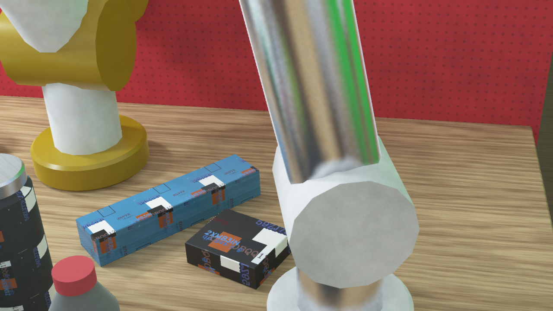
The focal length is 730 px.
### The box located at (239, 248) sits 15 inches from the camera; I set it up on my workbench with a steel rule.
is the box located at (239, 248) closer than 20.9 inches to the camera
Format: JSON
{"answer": true}

